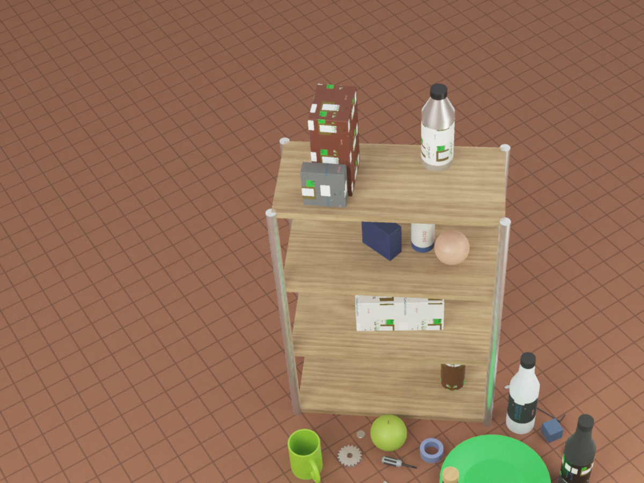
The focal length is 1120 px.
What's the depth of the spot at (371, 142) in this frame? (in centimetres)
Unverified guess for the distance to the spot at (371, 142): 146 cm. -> 303 cm
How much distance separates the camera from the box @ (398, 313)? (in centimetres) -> 227 cm
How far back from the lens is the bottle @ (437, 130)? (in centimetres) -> 196 cm
